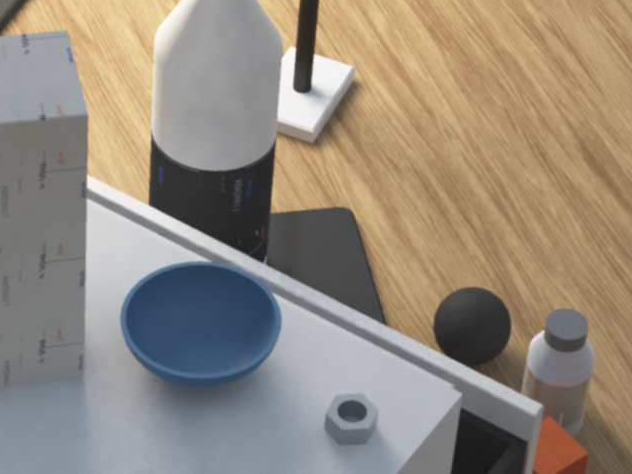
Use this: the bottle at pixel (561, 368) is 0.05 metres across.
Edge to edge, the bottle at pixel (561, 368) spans 0.05 metres.
